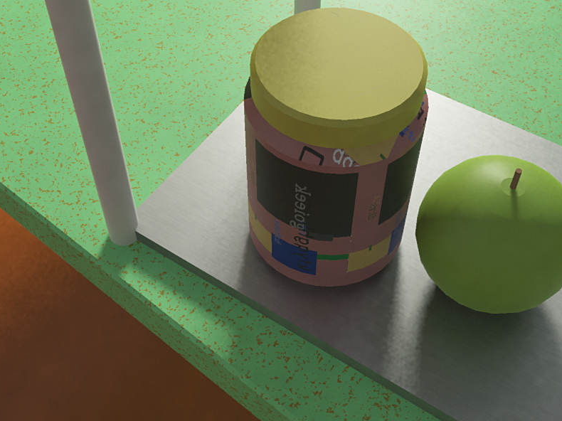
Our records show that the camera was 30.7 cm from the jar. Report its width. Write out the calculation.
Depth = 30.7 cm (given)
Edge pixels: (245, 130), (417, 162)
Span in the image = √((417 - 245)² + (162 - 130)²) = 175 px
Focal length ≈ 780 px
True span = depth × span in the image / focal length = 30.7 × 175 / 780 = 6.9 cm
